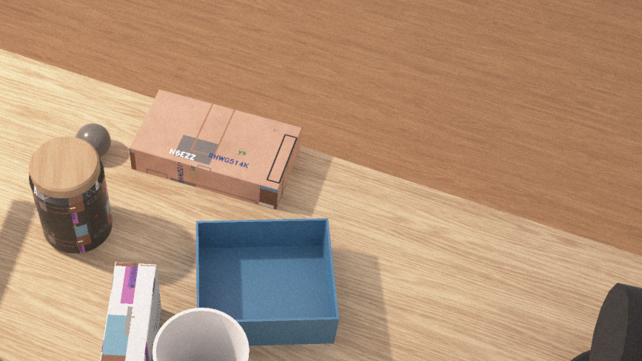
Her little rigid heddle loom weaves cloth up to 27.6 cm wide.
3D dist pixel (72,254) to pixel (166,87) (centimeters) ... 109.2
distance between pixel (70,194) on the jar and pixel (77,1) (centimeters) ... 137.9
